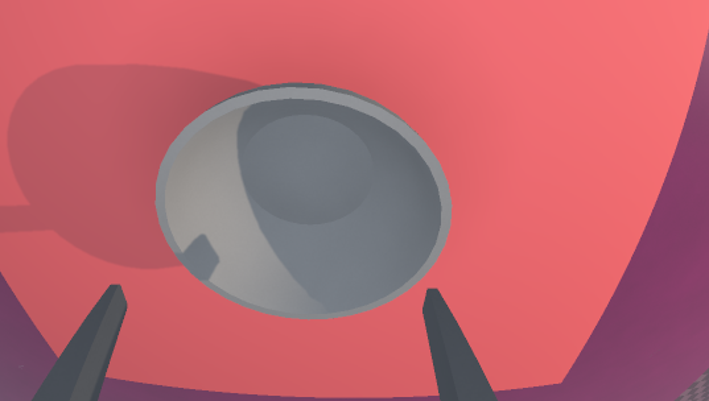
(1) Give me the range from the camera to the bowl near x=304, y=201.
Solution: About 0.161 m.
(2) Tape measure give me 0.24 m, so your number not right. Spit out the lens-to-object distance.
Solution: 0.24 m.
